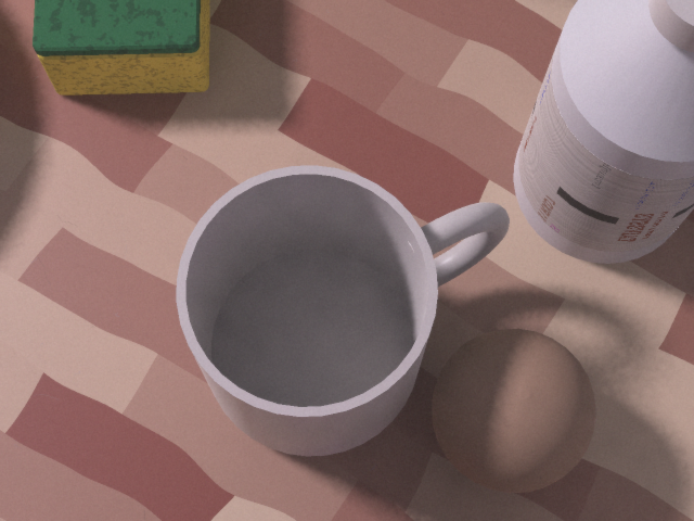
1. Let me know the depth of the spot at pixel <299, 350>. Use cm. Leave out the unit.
44.4
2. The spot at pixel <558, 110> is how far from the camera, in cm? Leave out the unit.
38.2
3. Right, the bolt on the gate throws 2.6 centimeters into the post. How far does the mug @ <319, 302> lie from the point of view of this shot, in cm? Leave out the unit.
44.9
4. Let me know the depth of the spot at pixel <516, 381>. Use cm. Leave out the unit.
38.7
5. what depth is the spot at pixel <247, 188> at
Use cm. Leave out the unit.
38
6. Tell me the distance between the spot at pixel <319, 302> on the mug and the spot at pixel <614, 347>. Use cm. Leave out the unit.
11.3
